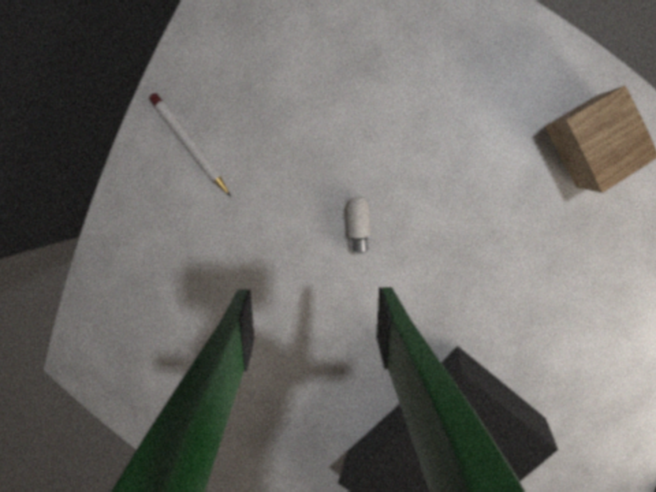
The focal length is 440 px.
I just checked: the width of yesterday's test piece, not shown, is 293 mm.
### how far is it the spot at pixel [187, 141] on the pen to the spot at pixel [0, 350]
2230 mm

